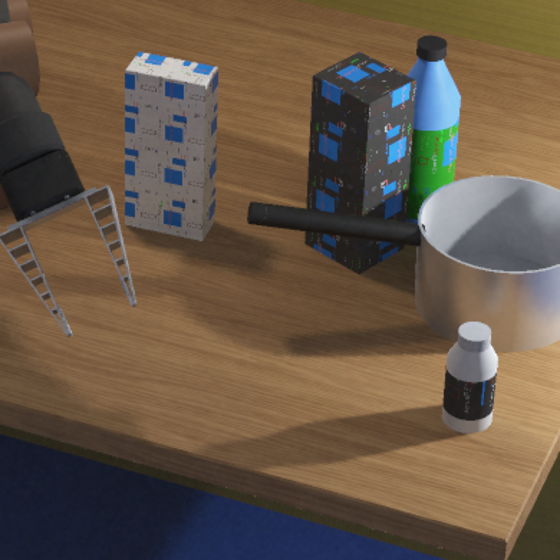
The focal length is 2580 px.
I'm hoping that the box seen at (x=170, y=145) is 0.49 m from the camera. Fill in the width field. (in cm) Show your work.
Distance ≈ 258.0 cm
Opposite edges: (125, 145), (215, 147)
Apparent size = √((215 - 125)² + (147 - 145)²) = 90 px
True size = distance × apparent size / focal length = 258.0 × 90 / 2580 = 9.0 cm
